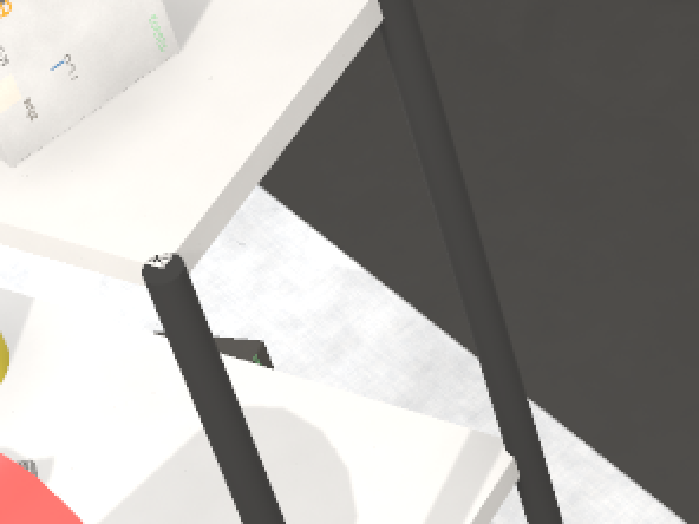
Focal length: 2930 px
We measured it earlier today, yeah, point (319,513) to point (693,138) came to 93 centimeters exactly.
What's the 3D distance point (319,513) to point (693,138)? 93 centimeters.
